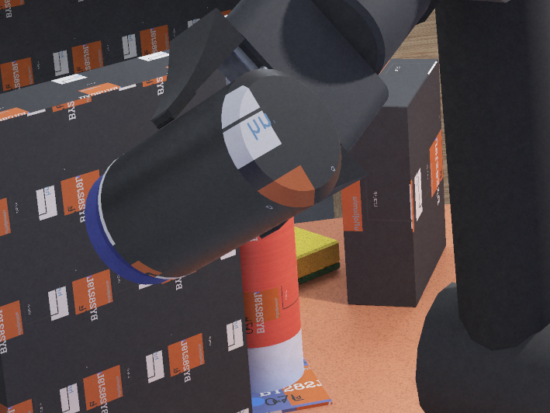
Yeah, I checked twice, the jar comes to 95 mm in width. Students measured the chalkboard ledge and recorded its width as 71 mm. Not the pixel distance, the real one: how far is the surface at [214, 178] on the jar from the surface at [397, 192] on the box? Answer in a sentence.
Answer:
It comes to 1043 mm.
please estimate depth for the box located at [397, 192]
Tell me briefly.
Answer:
Depth: 2218 mm.
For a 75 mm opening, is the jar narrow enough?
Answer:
nope
